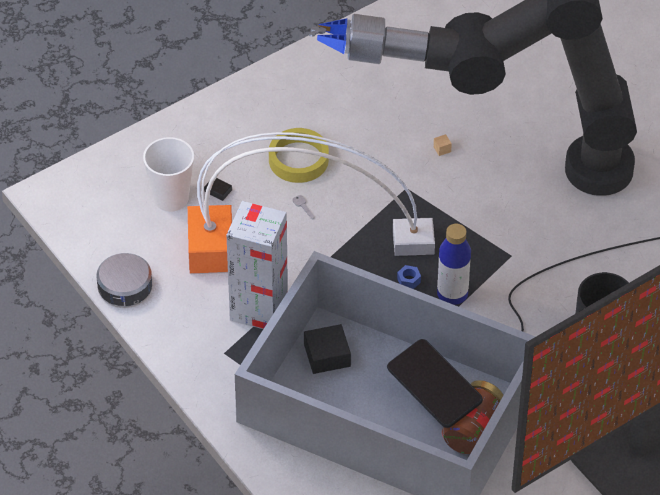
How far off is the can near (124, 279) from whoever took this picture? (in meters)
Roughly 4.31 m.

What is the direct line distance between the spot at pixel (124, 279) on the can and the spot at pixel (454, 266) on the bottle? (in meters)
Approximately 0.51 m.

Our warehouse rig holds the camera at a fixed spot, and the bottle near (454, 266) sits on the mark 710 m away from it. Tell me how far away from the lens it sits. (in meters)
About 4.25 m, going by the photo. Is 710 m a typo?

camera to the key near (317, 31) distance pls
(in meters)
Looks like 4.19 m.

